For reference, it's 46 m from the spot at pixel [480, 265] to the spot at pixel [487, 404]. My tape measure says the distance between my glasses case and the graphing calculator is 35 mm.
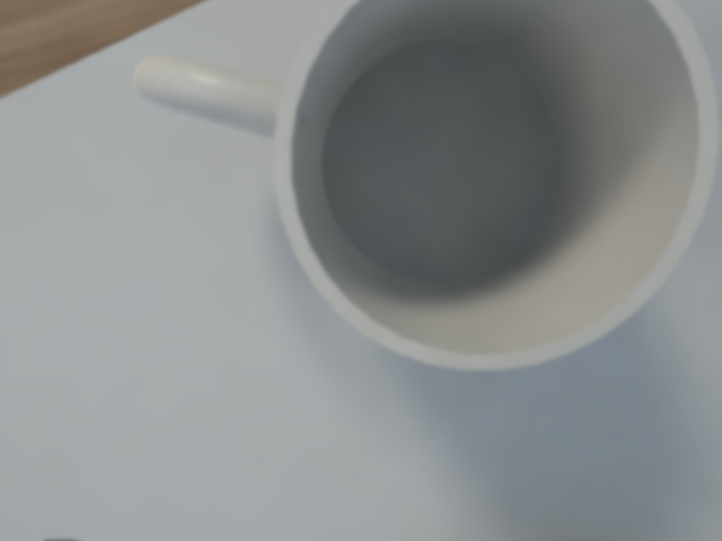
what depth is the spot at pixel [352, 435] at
210 mm
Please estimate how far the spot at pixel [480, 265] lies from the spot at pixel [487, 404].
About 46 mm, going by the photo. Is 46 m a typo?
